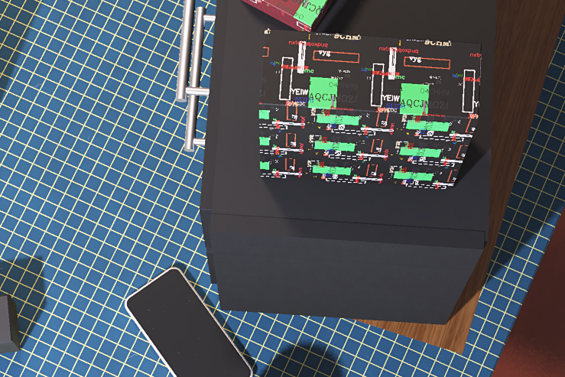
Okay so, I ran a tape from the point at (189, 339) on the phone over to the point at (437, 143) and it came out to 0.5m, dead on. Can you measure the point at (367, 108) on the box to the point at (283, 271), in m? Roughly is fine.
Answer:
0.3m
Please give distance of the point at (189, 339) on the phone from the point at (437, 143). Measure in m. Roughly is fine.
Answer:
0.5m
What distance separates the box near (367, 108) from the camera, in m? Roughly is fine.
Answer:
1.2m
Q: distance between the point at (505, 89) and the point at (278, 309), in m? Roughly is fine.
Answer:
0.3m
